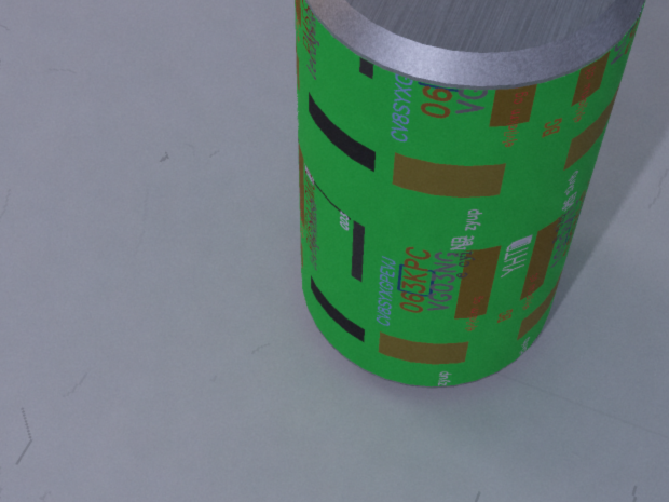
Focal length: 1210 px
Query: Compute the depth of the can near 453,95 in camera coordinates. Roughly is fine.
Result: 21 cm
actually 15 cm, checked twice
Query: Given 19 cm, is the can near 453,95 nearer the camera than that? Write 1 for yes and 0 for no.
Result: 1
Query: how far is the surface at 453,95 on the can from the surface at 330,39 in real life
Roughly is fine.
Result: 2 cm
